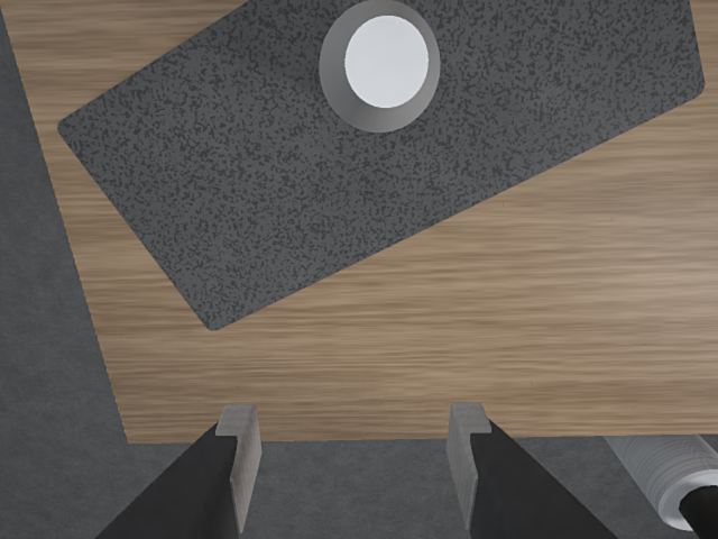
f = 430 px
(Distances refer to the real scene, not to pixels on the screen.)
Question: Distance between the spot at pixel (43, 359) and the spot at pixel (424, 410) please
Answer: about 140.7 centimetres

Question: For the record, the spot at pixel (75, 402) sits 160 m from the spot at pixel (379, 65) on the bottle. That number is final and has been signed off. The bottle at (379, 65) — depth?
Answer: about 15.5 centimetres

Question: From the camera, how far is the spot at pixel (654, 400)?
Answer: about 42.5 centimetres

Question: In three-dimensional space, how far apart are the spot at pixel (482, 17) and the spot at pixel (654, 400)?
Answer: about 39 centimetres

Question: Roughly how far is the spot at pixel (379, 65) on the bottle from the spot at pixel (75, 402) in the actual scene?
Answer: That 160 m doesn't fit this picture. I'd estimate 165 centimetres.

